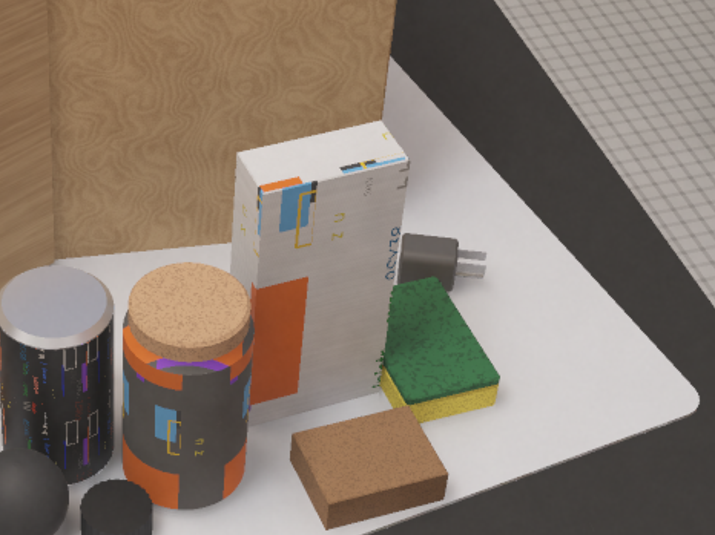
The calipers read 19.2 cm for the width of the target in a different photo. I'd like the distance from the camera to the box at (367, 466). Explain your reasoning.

Physical size ~ 7.9 cm
Endpoints: (303, 483), (433, 449)
Size in pixels = sqrt((433 - 303)**2 + (483 - 449)**2) = 134 px
Focal length ~ 1890 px
Distance from the camera = focal length * physical size / size in pixels = 1890 * 7.9 / 134 = 111.4 cm
